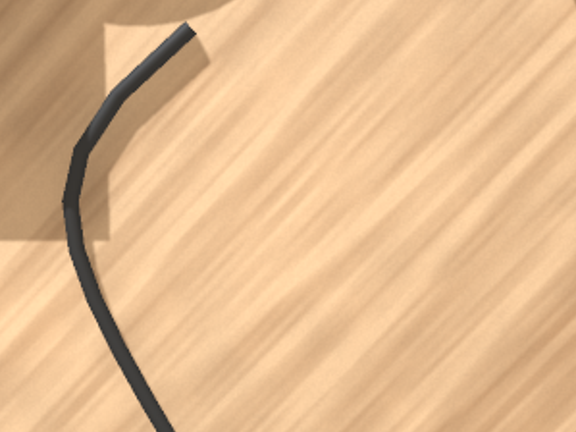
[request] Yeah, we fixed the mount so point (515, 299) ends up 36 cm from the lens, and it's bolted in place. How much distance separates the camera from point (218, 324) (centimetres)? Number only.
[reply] 36
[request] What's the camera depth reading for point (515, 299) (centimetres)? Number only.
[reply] 36
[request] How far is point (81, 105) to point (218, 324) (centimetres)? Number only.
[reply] 9.6
